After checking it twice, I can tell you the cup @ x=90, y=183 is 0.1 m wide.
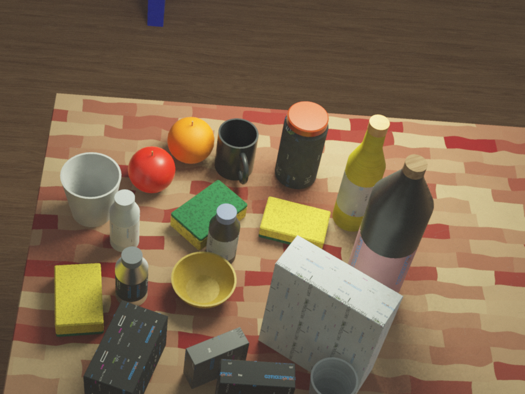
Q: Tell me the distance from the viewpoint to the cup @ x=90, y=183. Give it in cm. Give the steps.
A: Real size = 10.0 cm, as given
Opposite edges: (66, 197), (120, 179)
Size in pixels = √((120 − 66)² + (197 − 179)²) = 57 px
Focal length ≈ 940 px
Distance = focal length × real size ÷ size in pixels = 940 × 10.0 ÷ 57 = 164.9 cm
